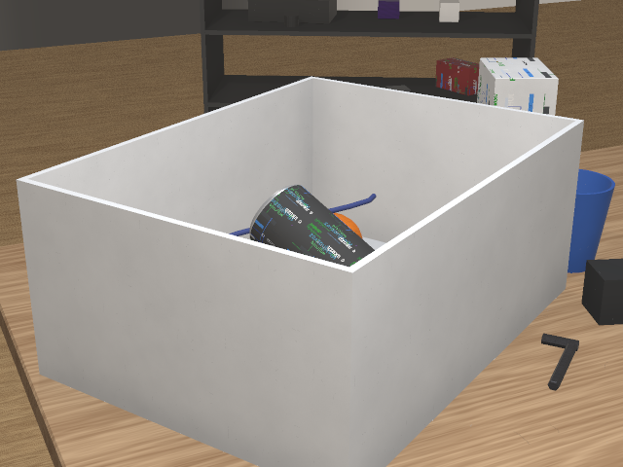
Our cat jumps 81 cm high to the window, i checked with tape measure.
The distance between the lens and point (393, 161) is 102.4 cm.
